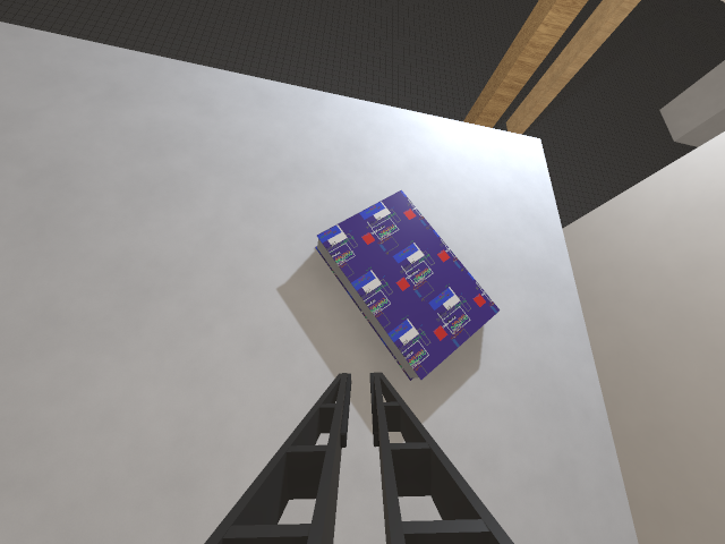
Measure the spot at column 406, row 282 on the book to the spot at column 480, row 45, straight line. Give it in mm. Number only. 2686
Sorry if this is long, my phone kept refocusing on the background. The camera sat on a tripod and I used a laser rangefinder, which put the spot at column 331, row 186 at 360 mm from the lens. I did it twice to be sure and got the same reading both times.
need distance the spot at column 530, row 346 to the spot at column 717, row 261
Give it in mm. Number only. 385
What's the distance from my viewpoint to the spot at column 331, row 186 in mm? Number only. 360
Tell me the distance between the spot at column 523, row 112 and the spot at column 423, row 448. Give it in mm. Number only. 2178
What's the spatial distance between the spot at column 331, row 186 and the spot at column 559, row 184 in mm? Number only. 1975
